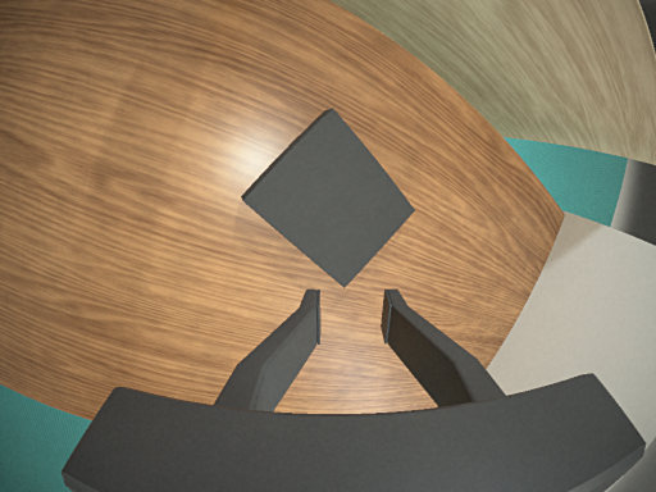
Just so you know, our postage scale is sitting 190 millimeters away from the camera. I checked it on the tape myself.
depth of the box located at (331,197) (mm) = 375
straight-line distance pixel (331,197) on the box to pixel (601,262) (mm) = 760
